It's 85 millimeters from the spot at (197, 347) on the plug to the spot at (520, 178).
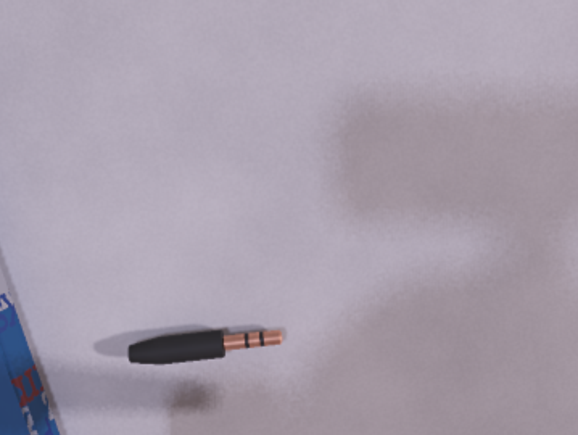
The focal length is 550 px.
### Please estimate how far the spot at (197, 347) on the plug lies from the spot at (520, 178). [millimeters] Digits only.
85

